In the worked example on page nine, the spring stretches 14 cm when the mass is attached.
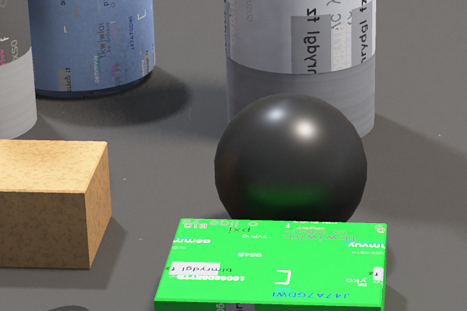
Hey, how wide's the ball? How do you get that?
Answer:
Depth ≈ 73.1 cm
Opposite edges: (215, 155), (366, 159)
Span in the image = √((366 − 215)² + (159 − 155)²) = 151 px
Focal length ≈ 1710 px
Physical span = depth × span in the image / focal length = 73.1 × 151 / 1710 = 6.5 cm
